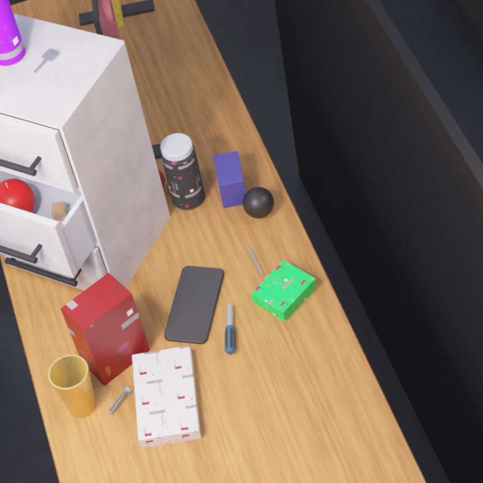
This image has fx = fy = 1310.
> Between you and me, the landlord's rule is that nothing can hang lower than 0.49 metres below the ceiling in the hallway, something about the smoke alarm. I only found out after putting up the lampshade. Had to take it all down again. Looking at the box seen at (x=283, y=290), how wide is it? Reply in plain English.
0.09 metres or so.
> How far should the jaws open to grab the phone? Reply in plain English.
Looks like 0.08 metres.
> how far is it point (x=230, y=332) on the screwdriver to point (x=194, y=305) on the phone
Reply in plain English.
0.09 metres or so.
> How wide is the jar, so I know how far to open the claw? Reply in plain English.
Probably around 0.06 metres.
